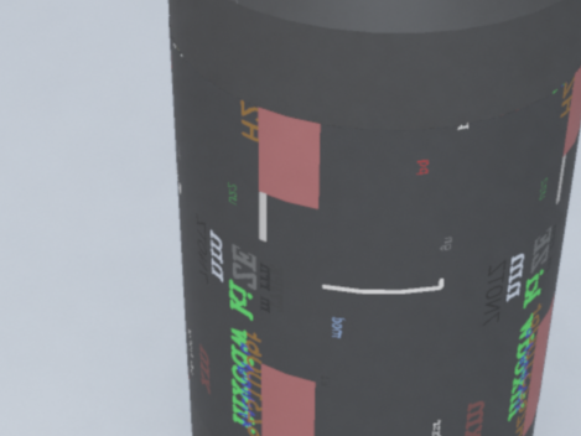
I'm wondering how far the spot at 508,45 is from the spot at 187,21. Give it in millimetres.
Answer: Somewhere around 45 mm.
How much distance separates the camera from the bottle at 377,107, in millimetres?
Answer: The bottle at 377,107 sits about 173 mm away.
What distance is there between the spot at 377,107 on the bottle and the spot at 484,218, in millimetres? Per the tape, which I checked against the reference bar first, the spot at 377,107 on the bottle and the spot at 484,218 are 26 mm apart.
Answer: It comes to 26 mm.
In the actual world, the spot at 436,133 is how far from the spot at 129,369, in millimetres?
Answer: I get 109 mm.
